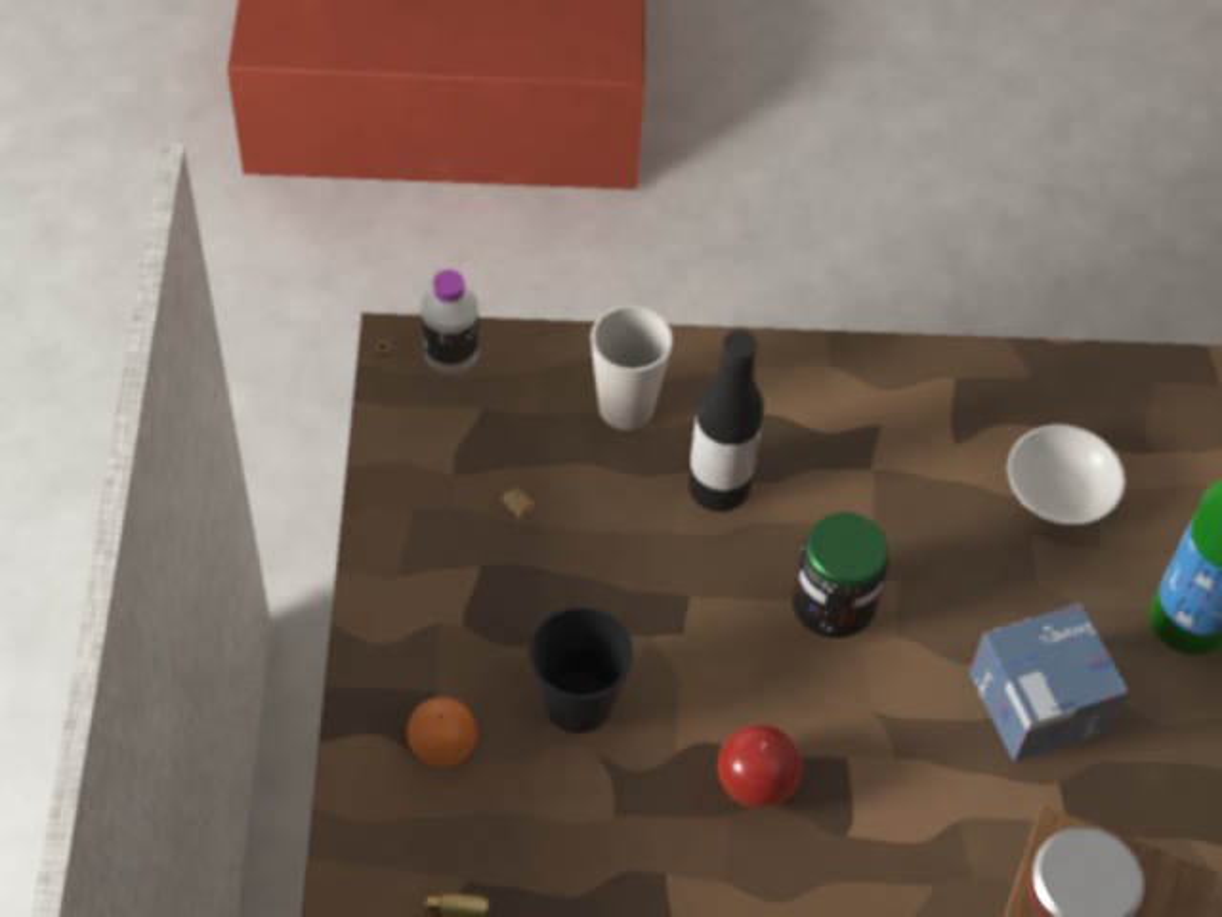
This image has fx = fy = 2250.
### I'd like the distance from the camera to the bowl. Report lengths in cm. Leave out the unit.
217

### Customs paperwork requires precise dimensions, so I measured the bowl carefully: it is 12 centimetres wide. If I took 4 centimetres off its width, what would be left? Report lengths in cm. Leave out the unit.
8

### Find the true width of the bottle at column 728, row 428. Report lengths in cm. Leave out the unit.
6

